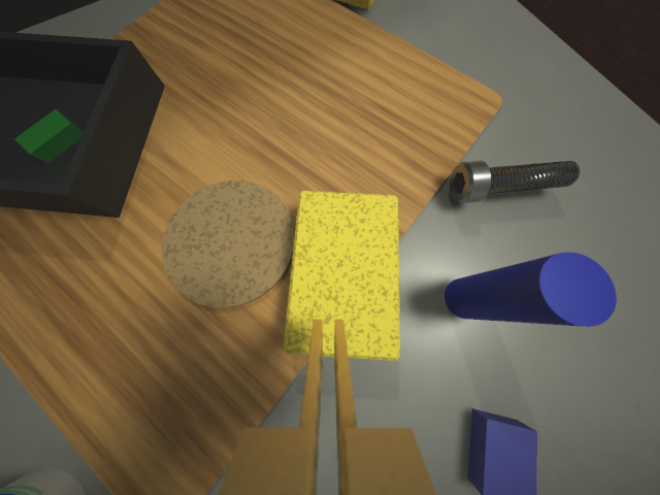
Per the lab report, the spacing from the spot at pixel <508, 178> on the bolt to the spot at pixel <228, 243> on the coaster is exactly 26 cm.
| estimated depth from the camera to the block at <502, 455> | 17 cm |
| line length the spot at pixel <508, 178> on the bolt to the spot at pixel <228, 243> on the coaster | 26 cm |
